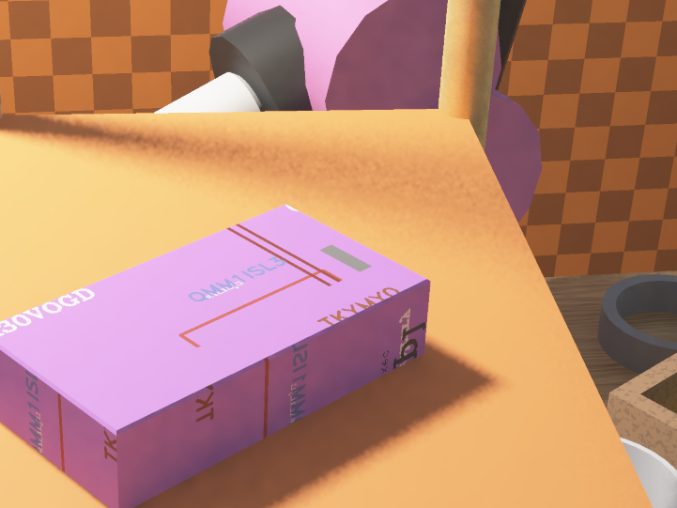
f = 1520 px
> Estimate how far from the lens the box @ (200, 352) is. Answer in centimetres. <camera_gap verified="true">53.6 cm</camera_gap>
53.6 cm
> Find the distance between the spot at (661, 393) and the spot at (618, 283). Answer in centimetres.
25.1 cm
